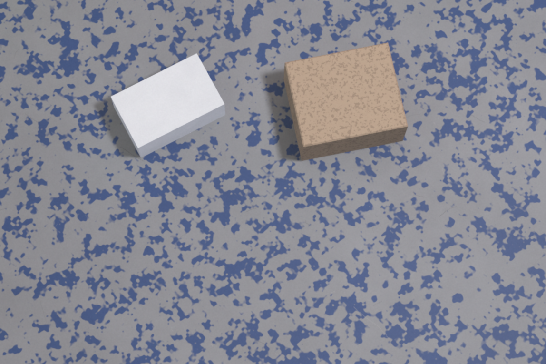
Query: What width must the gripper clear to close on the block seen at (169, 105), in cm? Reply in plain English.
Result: Width-wise, the block seen at (169, 105) comes in at 4 cm.
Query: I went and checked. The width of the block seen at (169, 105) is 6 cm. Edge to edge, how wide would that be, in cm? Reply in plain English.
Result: Width-wise, the block seen at (169, 105) comes in at 6 cm.
